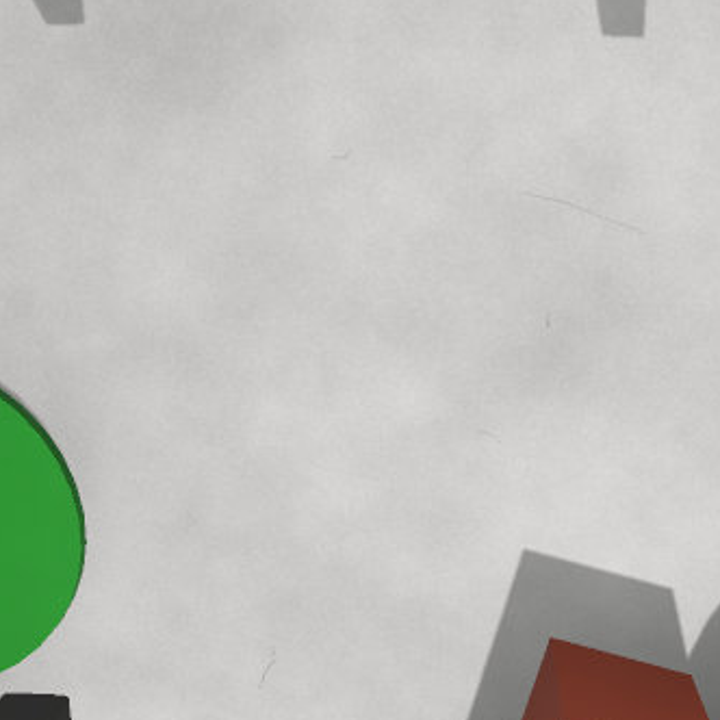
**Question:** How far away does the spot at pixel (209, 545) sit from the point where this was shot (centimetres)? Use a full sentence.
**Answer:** The camera is separated from the spot at pixel (209, 545) by 26.8 centimeters.

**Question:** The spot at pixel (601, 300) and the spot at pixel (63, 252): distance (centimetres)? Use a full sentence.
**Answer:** A string stretched from the spot at pixel (601, 300) to the spot at pixel (63, 252) would measure 12.4 centimeters.

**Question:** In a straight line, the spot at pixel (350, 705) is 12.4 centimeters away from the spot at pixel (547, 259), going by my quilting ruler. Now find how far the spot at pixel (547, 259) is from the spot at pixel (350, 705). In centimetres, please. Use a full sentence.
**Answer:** A straight line from the spot at pixel (350, 705) to the spot at pixel (547, 259) would be 12.4 centimeters long.

